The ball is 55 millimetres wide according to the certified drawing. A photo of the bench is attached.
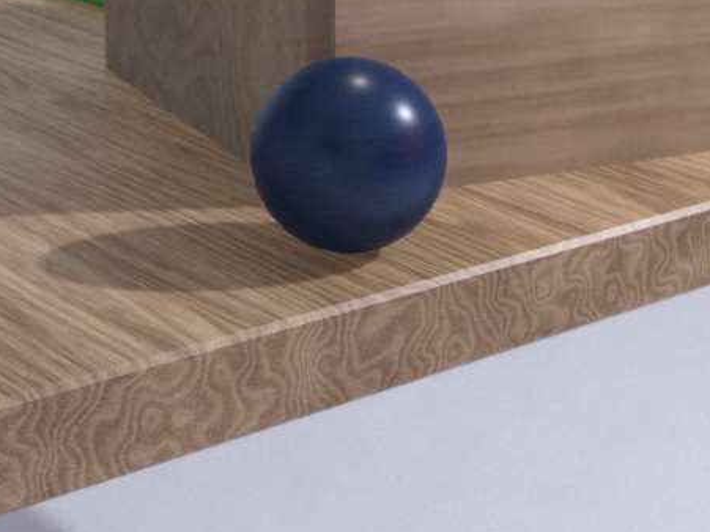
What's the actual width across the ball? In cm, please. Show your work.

Physical size = 5.5 cm (as stated)
No estimate is needed, so the answer is 5.5 cm.
